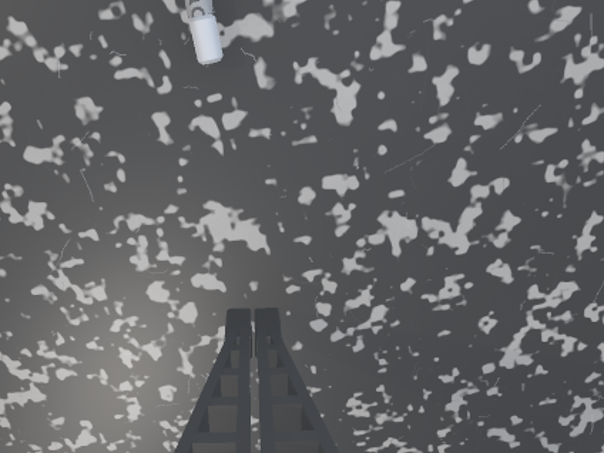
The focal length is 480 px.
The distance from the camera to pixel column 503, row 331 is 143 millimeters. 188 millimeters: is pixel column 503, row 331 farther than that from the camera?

No

